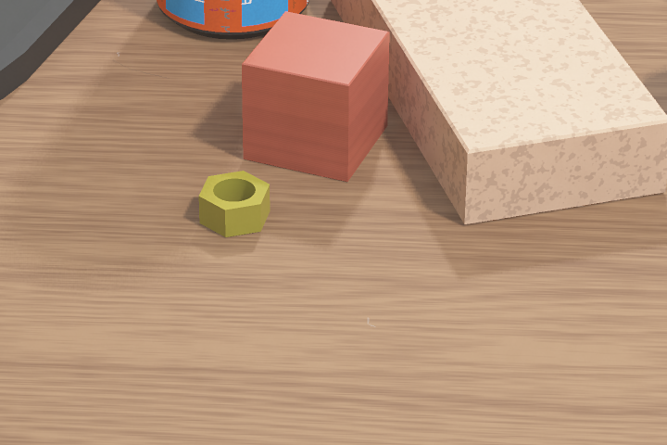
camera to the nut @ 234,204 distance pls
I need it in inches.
Roughly 30.1in from the viewpoint.
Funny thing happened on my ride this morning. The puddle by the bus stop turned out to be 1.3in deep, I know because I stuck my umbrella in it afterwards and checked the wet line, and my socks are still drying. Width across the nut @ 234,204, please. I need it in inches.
0.8in, roughly.
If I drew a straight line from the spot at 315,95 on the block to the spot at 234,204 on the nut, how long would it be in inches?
Close to 1.7in.
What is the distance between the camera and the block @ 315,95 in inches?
The camera is 30.7in from the block @ 315,95.
